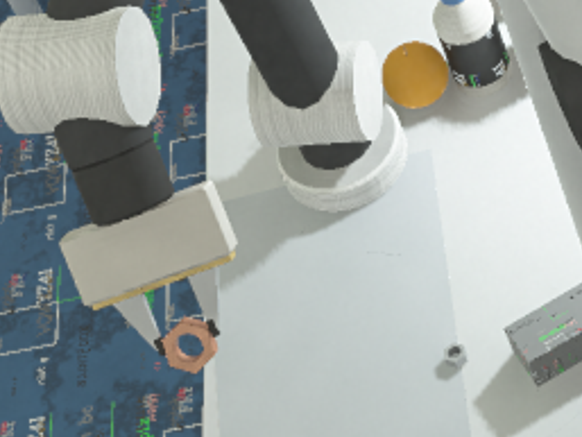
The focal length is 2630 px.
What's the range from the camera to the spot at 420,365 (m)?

2.4 m

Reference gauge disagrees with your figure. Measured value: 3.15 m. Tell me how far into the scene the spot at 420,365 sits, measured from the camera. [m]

3.15 m

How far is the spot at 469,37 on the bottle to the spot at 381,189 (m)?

0.22 m

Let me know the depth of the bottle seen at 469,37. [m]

3.3 m

